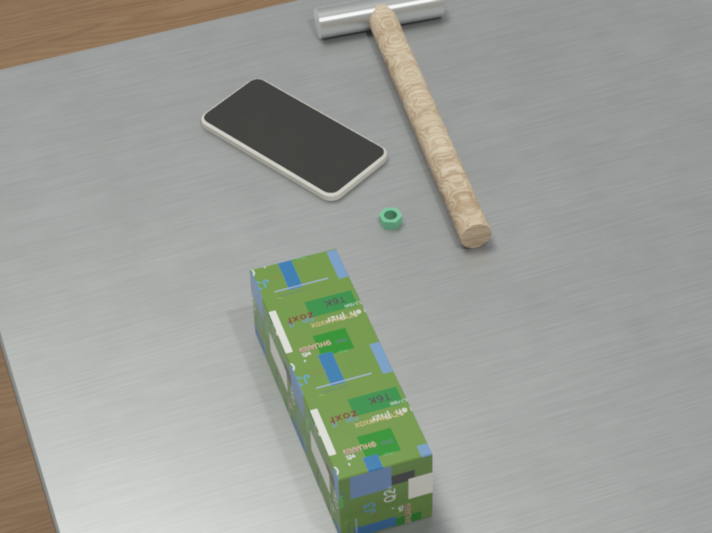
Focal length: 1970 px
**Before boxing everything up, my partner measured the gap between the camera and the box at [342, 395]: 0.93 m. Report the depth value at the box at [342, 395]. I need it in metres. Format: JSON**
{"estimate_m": 0.93}

